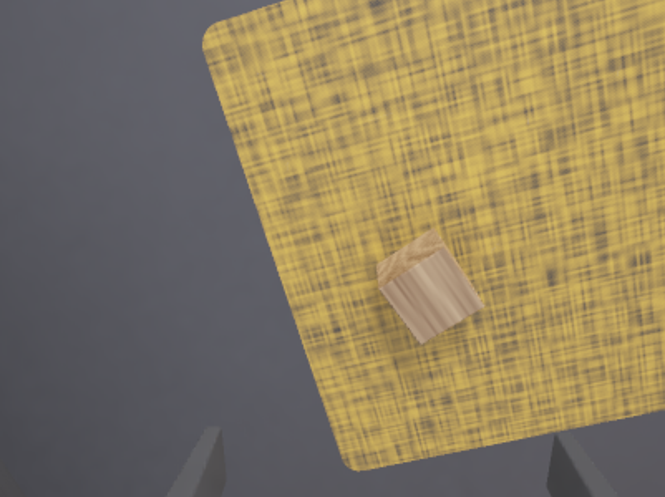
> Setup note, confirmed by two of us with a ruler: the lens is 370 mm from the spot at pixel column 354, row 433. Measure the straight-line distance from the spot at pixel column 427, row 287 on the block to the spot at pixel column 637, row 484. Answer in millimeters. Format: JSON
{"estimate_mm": 255}
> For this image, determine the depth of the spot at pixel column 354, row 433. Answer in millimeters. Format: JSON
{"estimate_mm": 370}
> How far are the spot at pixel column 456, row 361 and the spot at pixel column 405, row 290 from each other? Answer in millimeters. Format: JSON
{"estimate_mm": 95}
